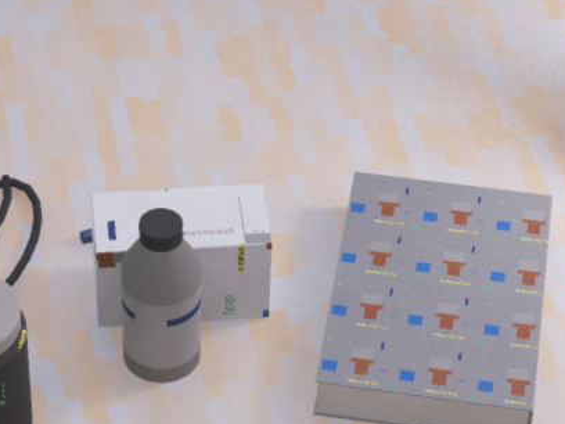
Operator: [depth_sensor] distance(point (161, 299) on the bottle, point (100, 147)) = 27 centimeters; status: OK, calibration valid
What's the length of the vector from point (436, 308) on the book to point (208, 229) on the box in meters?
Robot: About 0.17 m.
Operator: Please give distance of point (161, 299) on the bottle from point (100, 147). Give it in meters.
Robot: 0.27 m.
